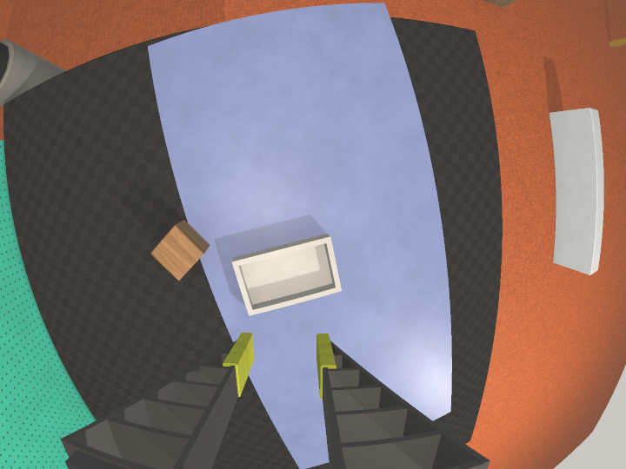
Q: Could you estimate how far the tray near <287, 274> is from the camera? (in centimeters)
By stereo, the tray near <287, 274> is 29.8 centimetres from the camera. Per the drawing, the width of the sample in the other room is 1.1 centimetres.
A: 29.8 centimetres.
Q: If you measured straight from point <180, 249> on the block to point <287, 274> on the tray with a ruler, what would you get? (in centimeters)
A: 11.1 centimetres.
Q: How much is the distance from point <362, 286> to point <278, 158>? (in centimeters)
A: 16.4 centimetres.
